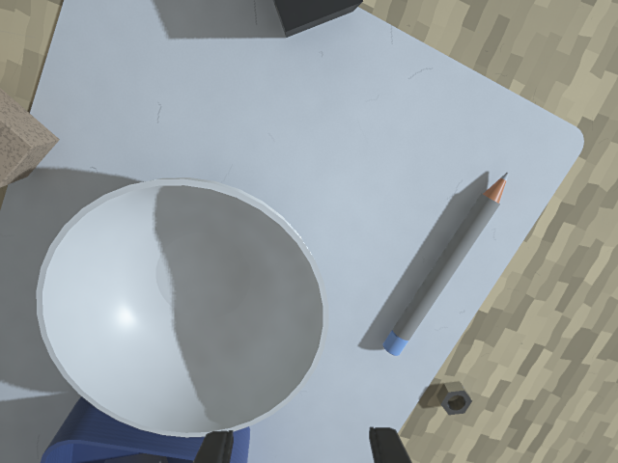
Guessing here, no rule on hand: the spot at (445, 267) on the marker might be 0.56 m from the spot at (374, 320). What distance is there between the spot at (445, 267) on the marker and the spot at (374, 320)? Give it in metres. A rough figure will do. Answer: 0.06 m
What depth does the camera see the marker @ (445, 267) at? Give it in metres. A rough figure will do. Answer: 0.29 m
